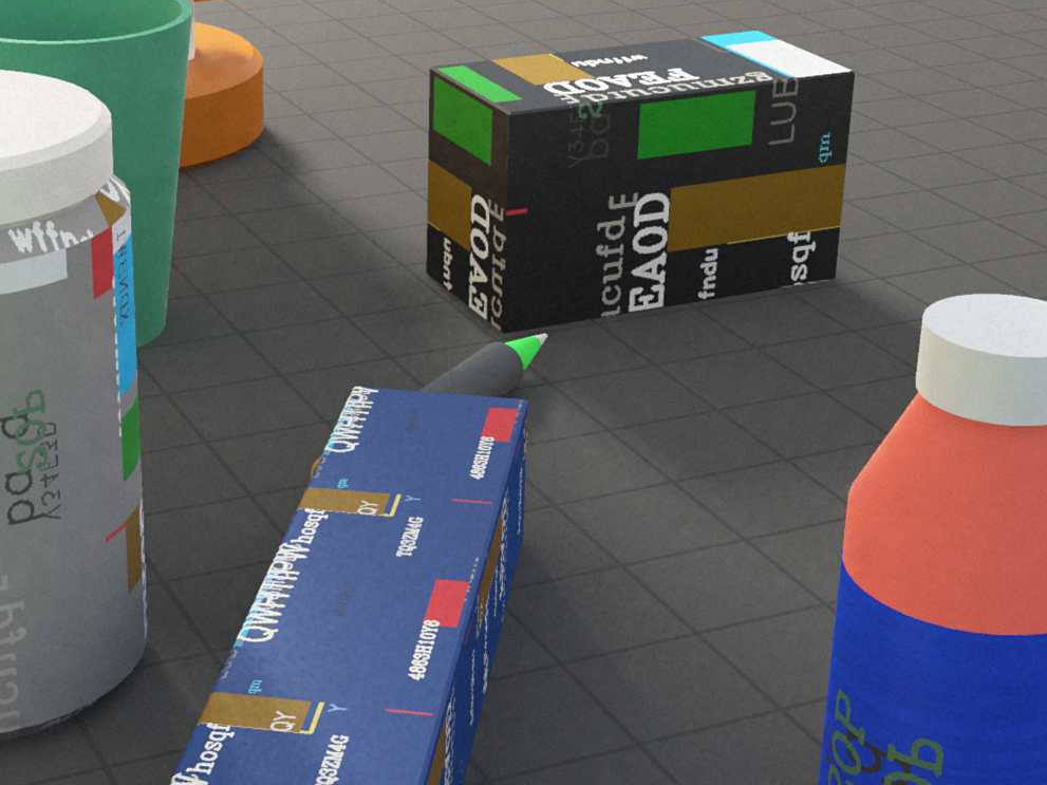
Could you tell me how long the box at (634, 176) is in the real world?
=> 142 mm
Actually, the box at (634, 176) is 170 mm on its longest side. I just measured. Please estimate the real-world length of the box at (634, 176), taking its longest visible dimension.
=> 170 mm
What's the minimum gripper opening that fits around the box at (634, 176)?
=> 109 mm
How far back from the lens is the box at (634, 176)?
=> 829 mm
